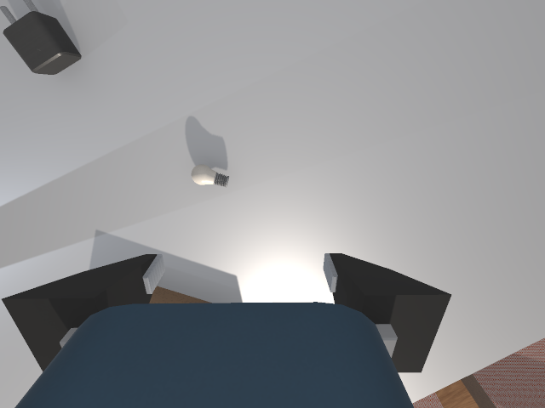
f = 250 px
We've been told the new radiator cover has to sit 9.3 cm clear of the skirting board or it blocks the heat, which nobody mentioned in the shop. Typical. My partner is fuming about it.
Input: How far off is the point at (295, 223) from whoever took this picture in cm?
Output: 26.8
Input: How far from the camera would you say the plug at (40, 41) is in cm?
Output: 18.1
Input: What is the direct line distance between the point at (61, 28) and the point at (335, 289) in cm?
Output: 26.8
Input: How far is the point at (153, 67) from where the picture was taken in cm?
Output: 20.9
